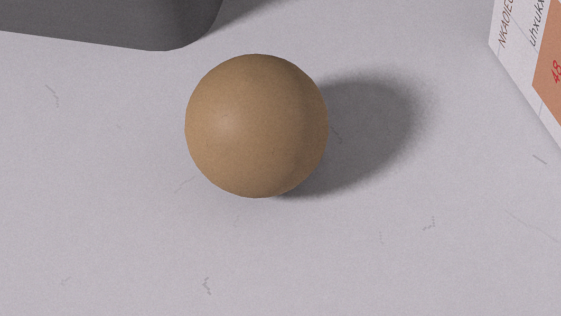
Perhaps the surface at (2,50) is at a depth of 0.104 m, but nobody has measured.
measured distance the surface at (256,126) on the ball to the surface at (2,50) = 0.126 m
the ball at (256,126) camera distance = 0.241 m
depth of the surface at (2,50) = 0.32 m
